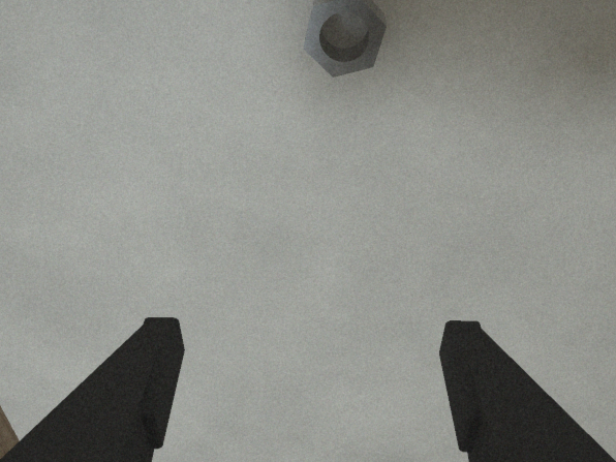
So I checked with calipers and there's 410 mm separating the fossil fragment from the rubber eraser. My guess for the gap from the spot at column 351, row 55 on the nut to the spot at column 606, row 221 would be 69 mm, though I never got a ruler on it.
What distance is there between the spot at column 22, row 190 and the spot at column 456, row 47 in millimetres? About 148 millimetres.
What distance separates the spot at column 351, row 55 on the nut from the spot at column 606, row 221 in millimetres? Roughly 104 millimetres.
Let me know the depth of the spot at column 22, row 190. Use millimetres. Around 198 millimetres.
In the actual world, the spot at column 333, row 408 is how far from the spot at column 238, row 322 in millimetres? roughly 66 millimetres
